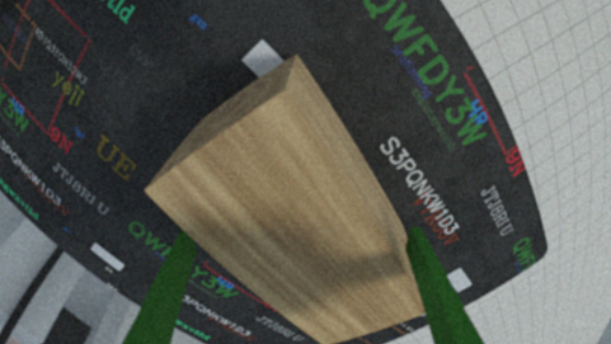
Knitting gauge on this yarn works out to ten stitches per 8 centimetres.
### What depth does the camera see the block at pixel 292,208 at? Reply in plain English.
The block at pixel 292,208 sits 10 centimetres from the camera.

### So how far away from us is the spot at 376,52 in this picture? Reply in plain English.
The distance between the lens and the spot at 376,52 is 13 centimetres.

